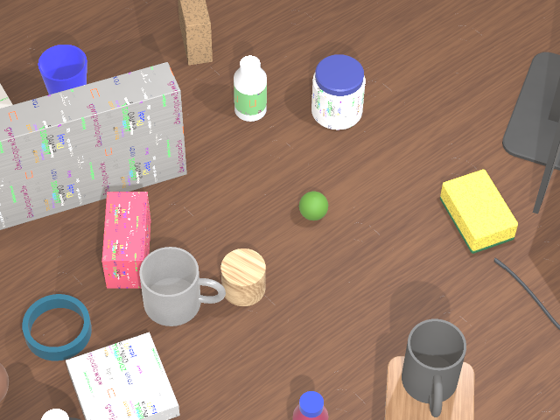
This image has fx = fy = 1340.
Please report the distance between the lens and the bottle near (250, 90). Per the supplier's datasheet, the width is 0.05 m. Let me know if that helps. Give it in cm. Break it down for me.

Physical span ≈ 5.0 cm, as given
Endpoints: (234, 88), (266, 88)
Span in pixels = 266 − 234 = 32 px
Depth = focal length × physical span / span in pixels = 1340 × 5.0 / 32 = 209.4 cm
